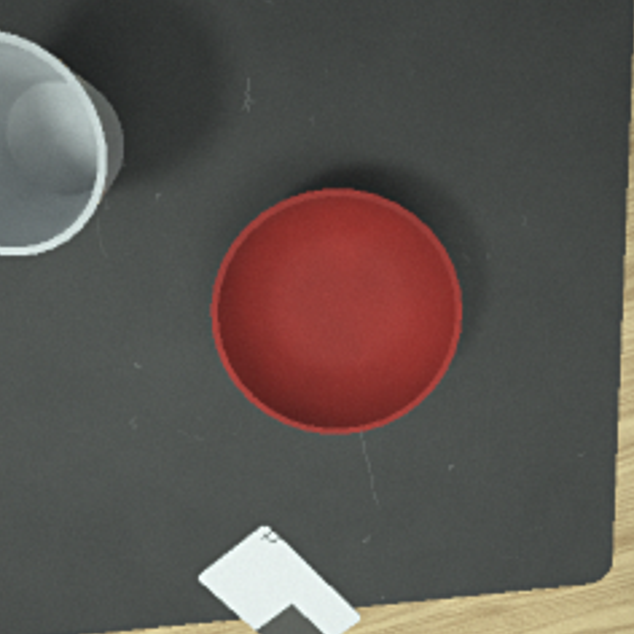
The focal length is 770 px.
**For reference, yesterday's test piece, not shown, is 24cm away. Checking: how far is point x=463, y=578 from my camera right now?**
43.4cm

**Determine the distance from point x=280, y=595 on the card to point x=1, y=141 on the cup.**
27.8cm

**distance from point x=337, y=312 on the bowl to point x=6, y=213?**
15.6cm

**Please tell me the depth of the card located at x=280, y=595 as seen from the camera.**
43.6cm

